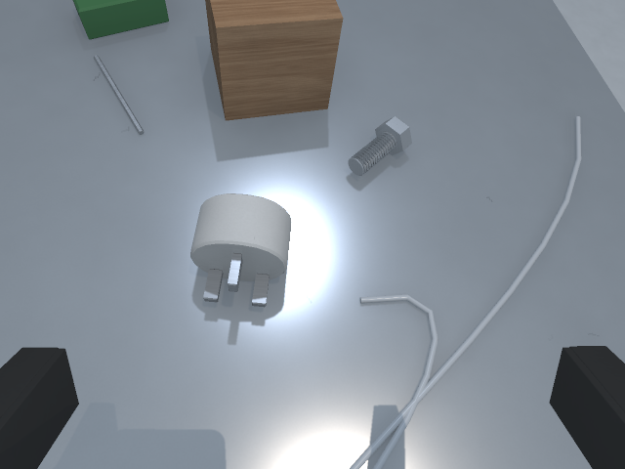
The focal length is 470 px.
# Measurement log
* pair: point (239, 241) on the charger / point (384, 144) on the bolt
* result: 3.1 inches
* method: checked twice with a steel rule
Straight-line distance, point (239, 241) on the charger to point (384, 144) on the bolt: 3.1 inches.
